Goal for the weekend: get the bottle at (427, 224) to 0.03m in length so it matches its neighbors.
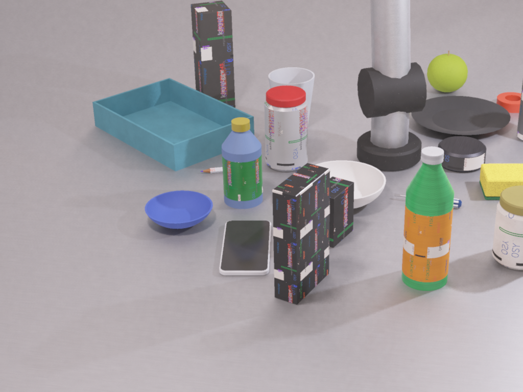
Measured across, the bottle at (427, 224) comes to 0.07m.
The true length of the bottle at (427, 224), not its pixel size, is 0.21m.
